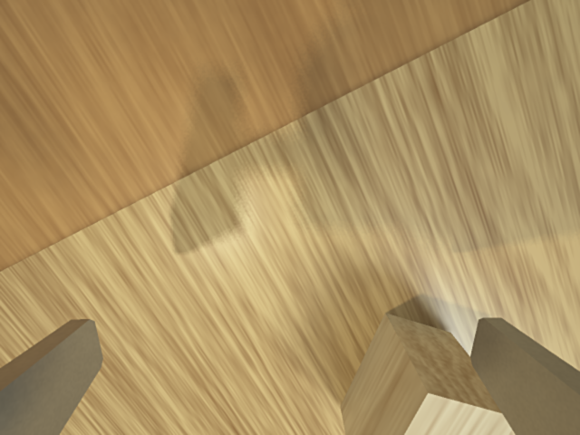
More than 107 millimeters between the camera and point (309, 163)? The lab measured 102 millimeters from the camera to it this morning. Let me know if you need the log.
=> no
